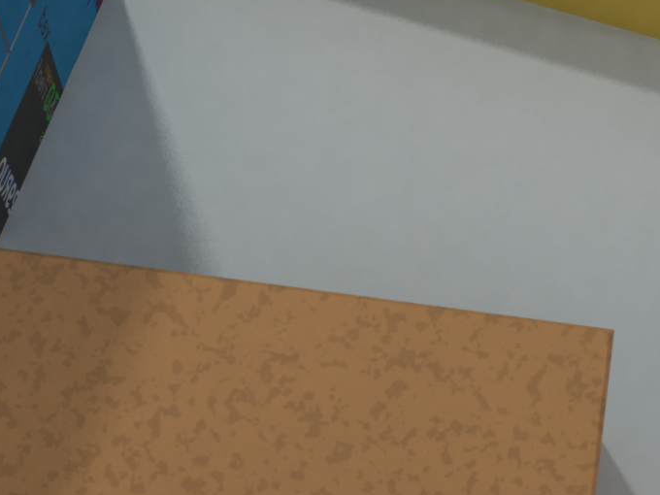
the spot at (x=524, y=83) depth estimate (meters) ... 0.466
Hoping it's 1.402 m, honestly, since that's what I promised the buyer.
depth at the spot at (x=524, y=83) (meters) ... 0.466
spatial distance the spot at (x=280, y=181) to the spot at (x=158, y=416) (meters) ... 0.084
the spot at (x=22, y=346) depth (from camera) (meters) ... 0.393
